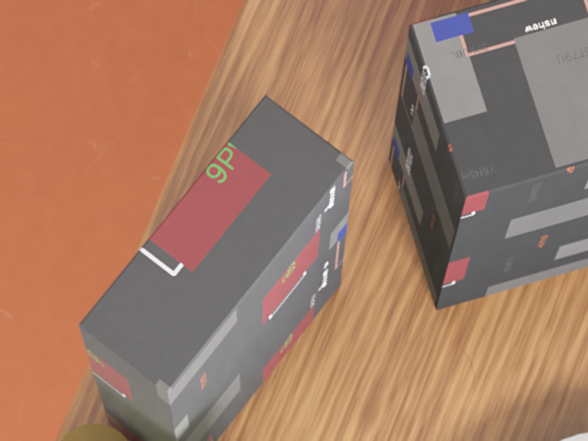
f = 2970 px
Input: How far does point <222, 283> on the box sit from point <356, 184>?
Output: 8.3 inches
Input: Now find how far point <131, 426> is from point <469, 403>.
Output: 5.3 inches
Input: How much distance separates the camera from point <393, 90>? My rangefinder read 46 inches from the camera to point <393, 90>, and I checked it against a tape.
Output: 46 inches
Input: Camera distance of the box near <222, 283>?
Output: 37.6 inches
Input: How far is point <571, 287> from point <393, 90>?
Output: 4.1 inches
